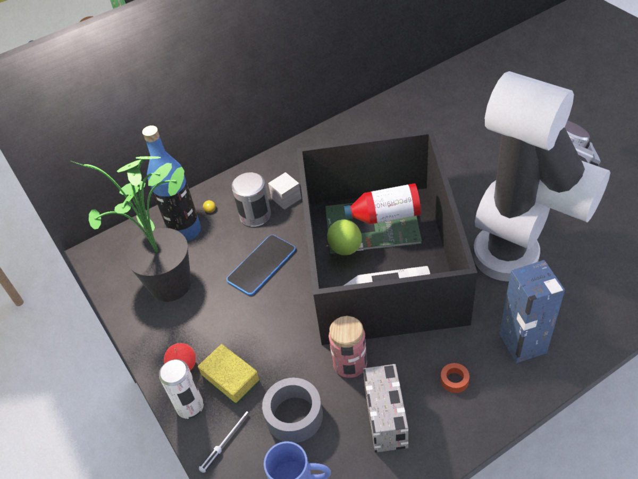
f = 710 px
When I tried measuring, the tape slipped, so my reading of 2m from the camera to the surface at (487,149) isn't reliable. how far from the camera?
1.73m, roughly.
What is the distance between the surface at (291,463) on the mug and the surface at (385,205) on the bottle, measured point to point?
~0.55m
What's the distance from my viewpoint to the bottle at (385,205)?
Roughly 1.47m from the viewpoint.
